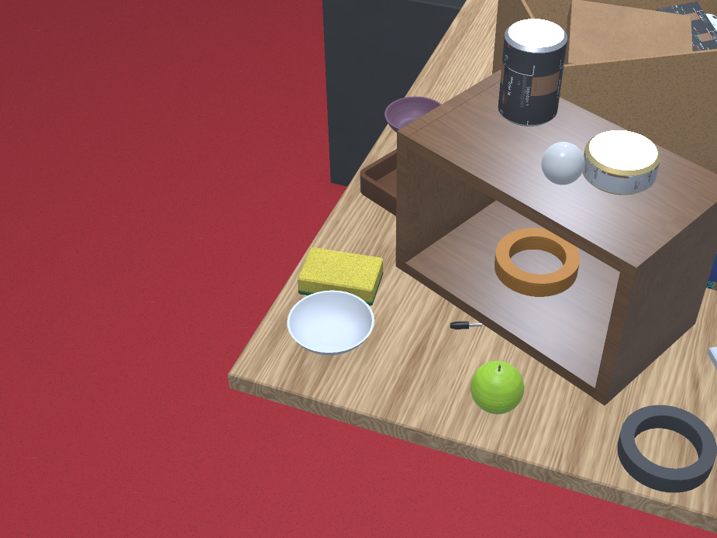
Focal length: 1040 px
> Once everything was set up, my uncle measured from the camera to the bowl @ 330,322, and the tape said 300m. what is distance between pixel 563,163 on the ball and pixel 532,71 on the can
It's about 0.133m.
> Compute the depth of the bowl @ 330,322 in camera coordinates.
I think there's been a mix-up: it looks like 1.355m, not 300m.
